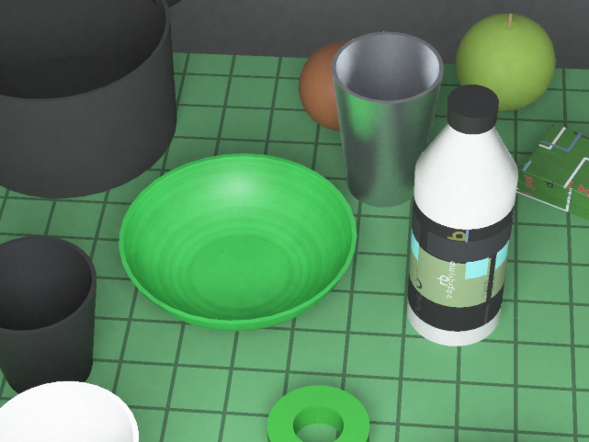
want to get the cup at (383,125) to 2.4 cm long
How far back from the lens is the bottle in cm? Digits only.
90.6
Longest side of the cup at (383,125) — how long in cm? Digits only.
12.2
